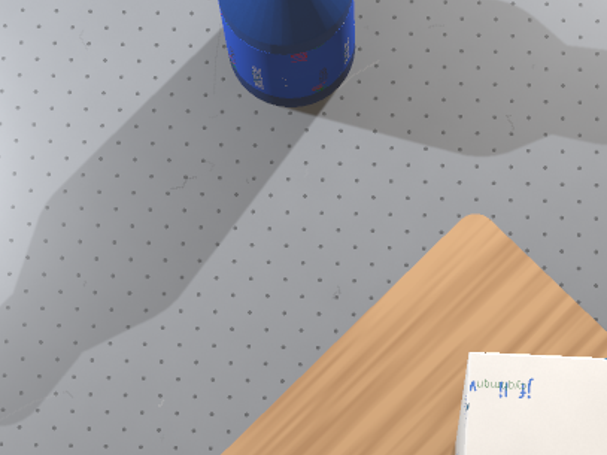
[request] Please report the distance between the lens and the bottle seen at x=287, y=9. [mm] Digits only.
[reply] 1162
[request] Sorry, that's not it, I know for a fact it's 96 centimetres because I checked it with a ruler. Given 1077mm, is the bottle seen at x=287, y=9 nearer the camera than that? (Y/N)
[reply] Y.
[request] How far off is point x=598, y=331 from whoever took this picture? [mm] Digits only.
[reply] 1022
